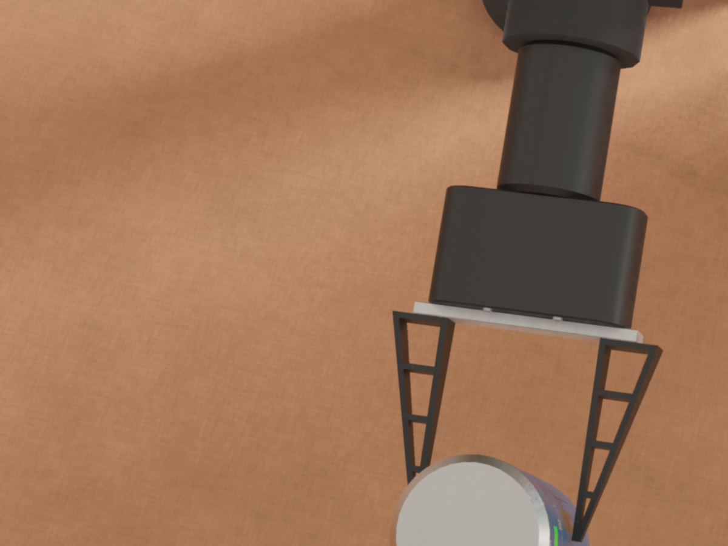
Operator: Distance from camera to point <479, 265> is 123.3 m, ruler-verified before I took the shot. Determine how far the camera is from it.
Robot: I think there's been a mix-up: it looks like 123.3 centimetres, not 123.3 m.
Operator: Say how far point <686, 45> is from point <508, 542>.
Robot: Roughly 59.9 centimetres.
